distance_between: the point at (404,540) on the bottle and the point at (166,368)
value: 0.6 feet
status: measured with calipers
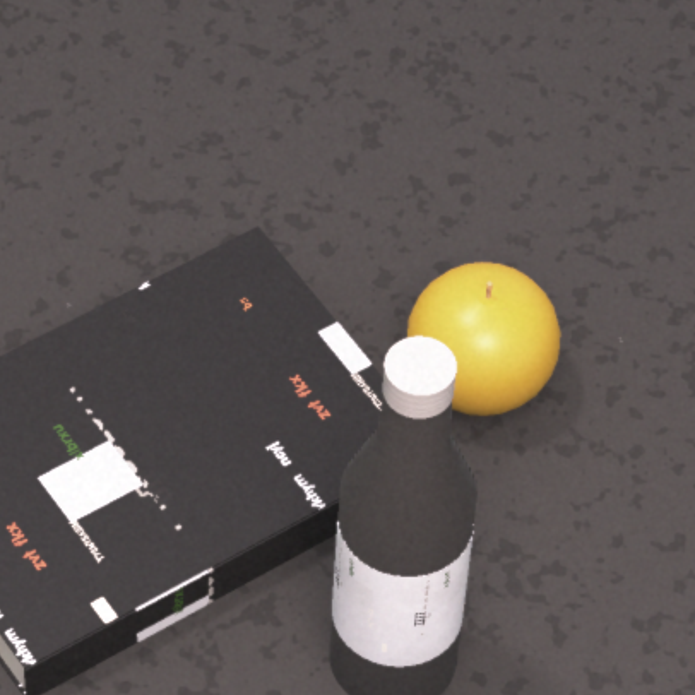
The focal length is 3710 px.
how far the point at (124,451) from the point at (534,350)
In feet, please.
0.5 feet
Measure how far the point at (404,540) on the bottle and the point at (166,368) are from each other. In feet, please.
0.6 feet
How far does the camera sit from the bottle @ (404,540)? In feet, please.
4.2 feet
